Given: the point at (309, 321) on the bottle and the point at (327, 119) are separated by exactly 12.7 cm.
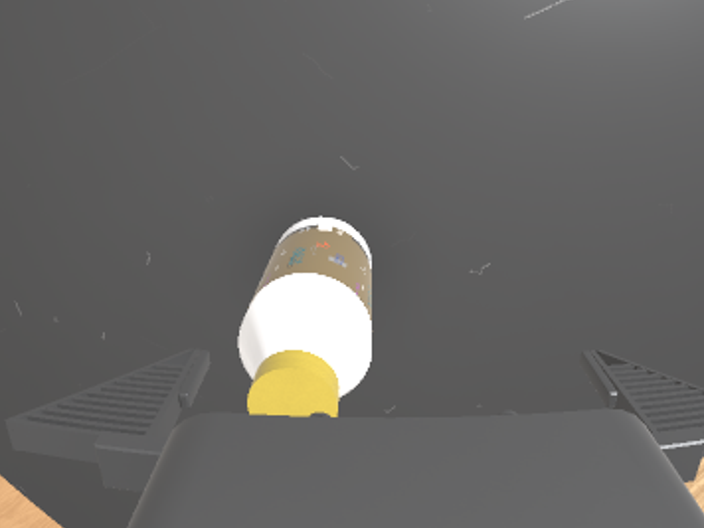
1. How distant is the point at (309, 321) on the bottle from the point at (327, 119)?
12.7 cm
